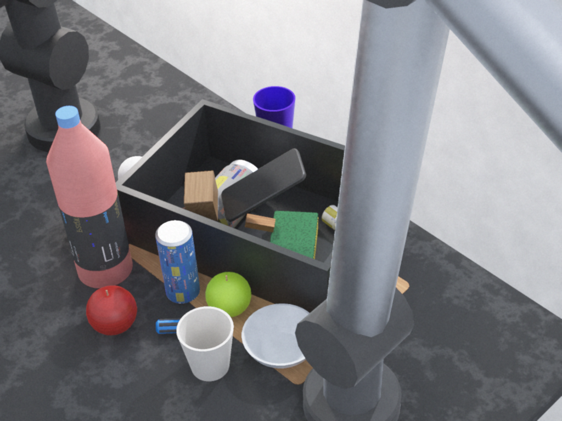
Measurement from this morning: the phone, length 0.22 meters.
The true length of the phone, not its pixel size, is 0.22 meters.
